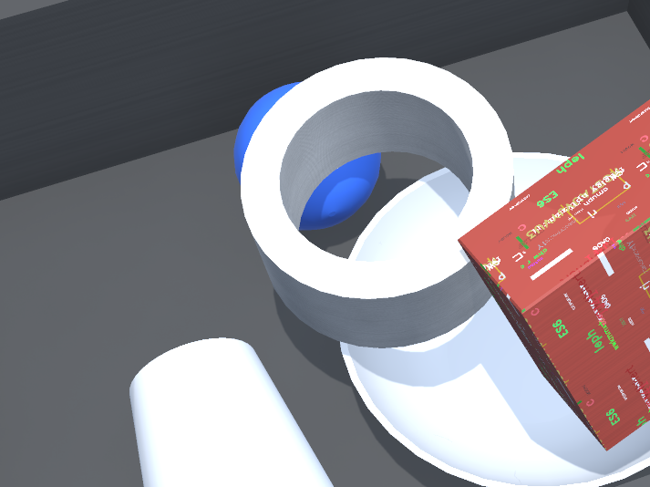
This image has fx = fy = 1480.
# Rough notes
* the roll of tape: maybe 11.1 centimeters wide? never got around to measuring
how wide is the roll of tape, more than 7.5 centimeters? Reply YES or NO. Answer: YES
